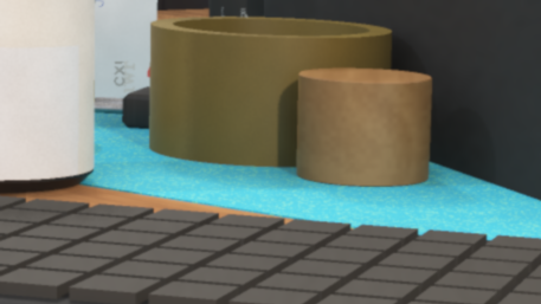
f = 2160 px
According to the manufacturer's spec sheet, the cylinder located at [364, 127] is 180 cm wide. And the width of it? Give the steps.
180 cm can't be right, so I'll go by the picture.
Depth ≈ 77.1 cm
Endpoints: (297, 126), (429, 129)
Apparent size = √((429 - 297)² + (129 - 126)²) = 132 px
Actual size = depth × apparent size / focal length = 77.1 × 132 / 2160 = 4.7 cm
